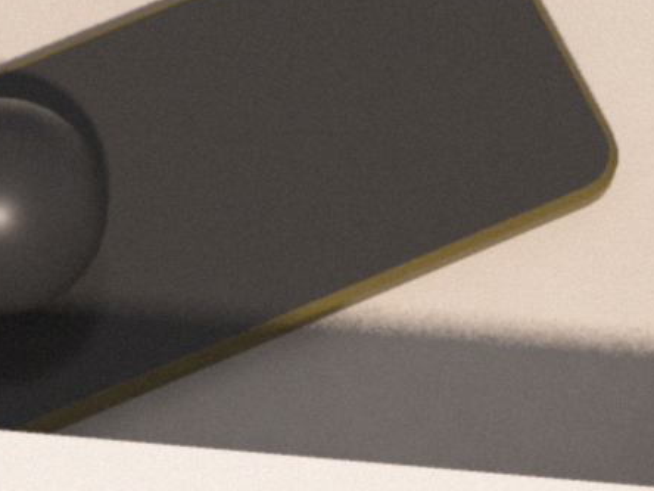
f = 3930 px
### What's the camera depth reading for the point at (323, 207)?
Approximately 80.3 cm

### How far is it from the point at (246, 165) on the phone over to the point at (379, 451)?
Approximately 6.5 cm

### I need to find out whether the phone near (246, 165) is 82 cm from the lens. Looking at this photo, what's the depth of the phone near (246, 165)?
Approximately 80.5 cm

